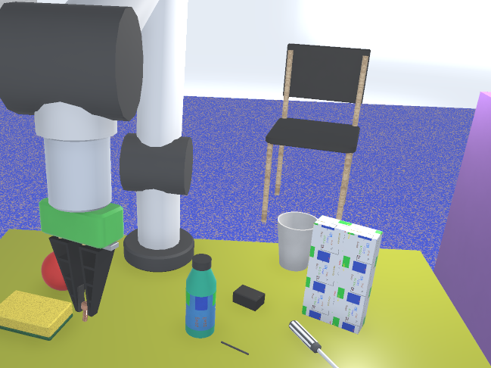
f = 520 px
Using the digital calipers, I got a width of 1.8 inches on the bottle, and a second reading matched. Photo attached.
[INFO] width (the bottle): 1.8 inches
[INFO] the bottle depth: 31.7 inches
